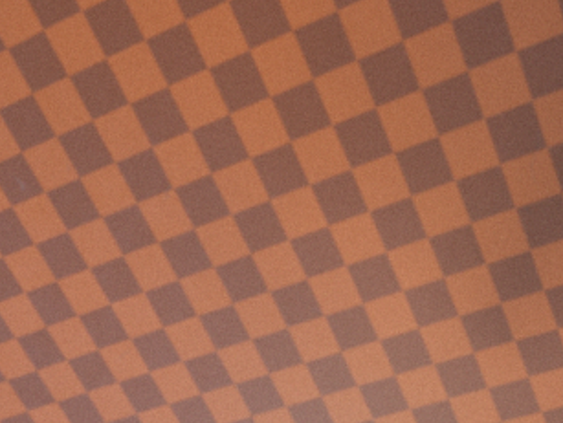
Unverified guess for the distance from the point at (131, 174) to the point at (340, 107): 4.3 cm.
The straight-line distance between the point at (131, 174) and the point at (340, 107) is 4.1 cm.
